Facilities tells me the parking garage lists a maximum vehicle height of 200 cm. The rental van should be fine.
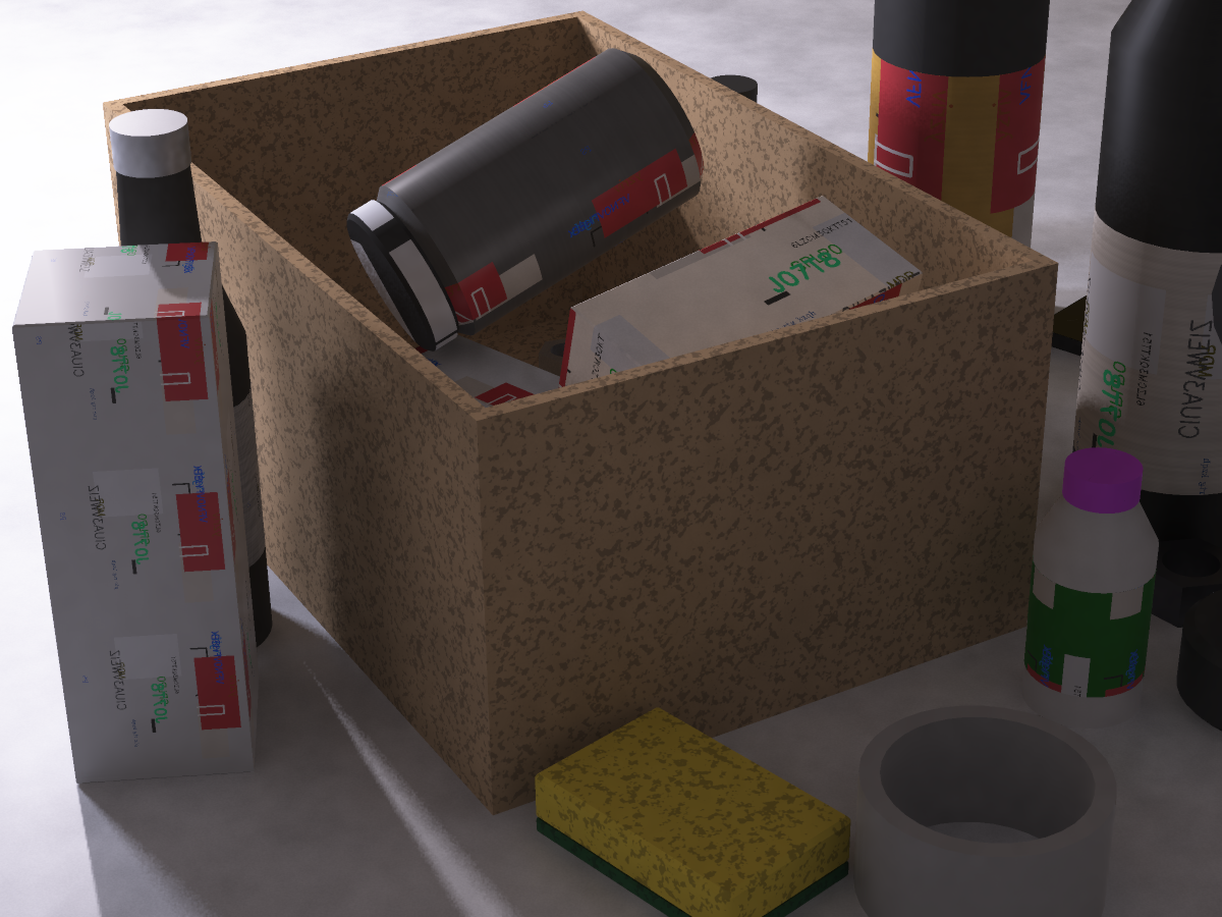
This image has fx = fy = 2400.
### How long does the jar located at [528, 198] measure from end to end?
15.5 cm

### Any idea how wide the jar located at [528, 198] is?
7.4 cm

